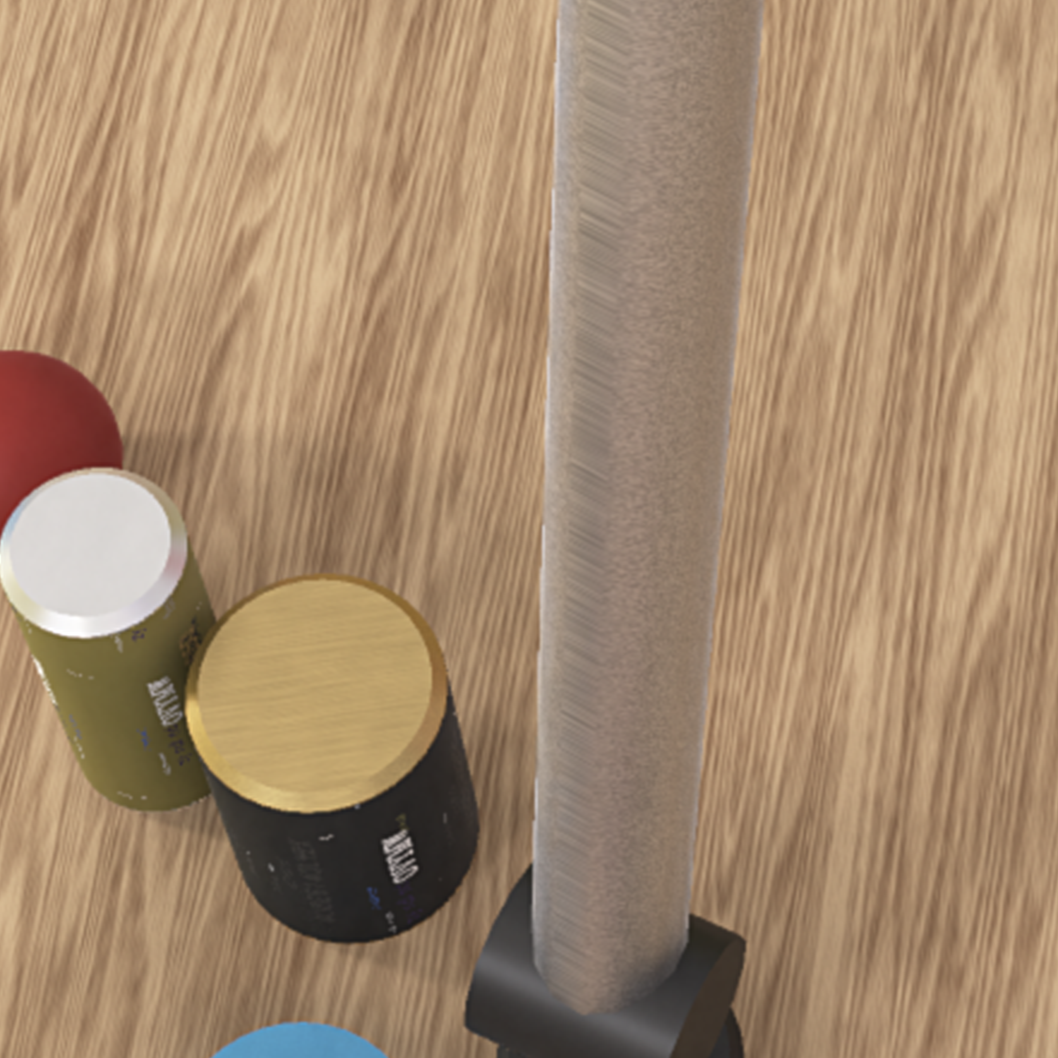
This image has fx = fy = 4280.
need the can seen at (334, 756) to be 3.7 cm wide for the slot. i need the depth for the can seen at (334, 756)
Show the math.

Real size ≈ 7.1 cm
Edge pixels: (212, 789), (459, 728)
Size in pixels = sqrt((459 - 212)^2 + (789 - 728)^2) = 254 px
Distance from the camera = focal length * real size / size in pixels = 4280 * 7.1 / 254 = 119.6 cm
